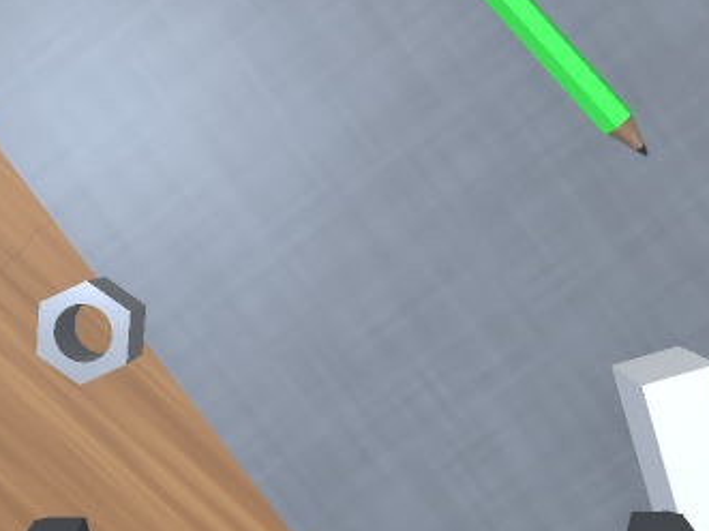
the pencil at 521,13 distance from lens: 19.2 cm.
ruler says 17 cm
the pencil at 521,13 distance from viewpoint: 17 cm.
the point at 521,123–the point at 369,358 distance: 7.1 cm.
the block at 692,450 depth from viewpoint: 16.2 cm.
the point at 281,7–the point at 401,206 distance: 5.8 cm.
